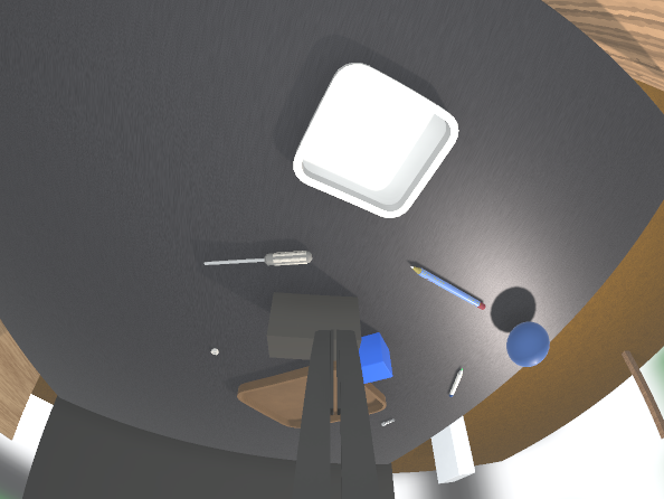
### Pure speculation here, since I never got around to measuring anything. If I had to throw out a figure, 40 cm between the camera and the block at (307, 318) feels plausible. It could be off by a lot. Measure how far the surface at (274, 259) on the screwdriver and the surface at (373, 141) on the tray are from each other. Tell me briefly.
Around 14.9 cm, point to point.

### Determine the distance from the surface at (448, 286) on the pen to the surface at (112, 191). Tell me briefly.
Looks like 38.1 cm.

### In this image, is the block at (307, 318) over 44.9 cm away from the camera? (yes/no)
No.

